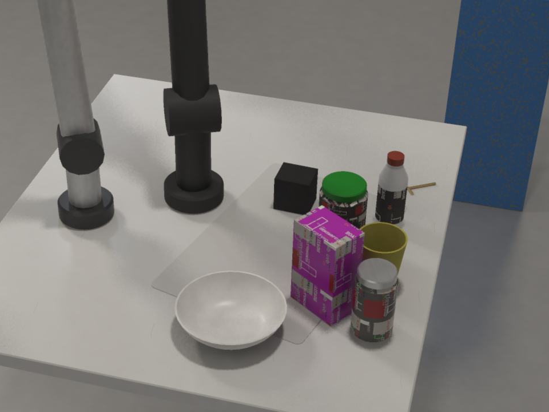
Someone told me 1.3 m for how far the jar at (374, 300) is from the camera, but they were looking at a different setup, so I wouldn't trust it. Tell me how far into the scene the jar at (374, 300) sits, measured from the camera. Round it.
1.7 m.

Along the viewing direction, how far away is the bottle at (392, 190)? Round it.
1.9 m.

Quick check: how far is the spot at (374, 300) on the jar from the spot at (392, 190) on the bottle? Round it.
0.3 m.

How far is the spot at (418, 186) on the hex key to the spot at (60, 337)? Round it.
0.7 m.

